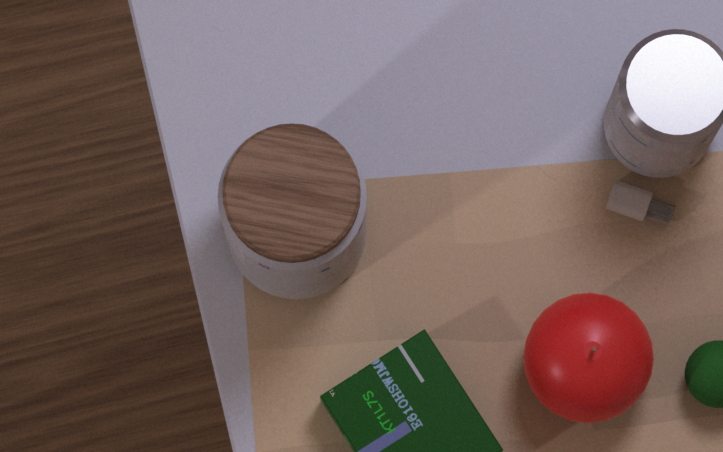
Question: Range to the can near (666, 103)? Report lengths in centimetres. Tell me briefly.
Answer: Estimated at 180 centimetres.

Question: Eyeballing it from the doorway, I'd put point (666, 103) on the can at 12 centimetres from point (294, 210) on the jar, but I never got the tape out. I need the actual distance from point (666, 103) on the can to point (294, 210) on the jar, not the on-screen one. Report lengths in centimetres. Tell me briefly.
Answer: 22 centimetres or so.

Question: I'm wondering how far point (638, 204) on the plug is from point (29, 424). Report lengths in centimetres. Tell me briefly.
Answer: Approximately 90 centimetres.

